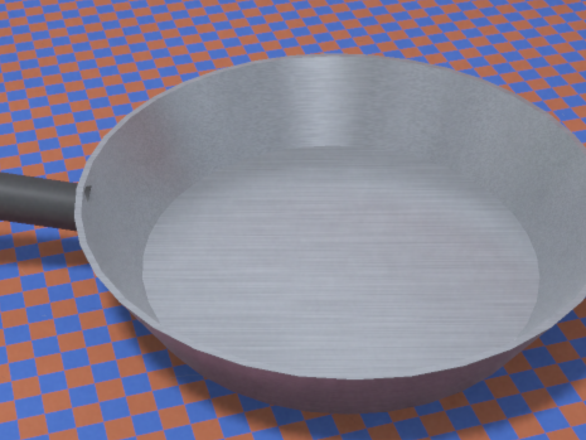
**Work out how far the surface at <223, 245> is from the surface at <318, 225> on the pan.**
1.9 inches

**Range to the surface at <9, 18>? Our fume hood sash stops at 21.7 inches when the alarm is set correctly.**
29.2 inches

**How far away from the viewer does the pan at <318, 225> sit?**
22.2 inches

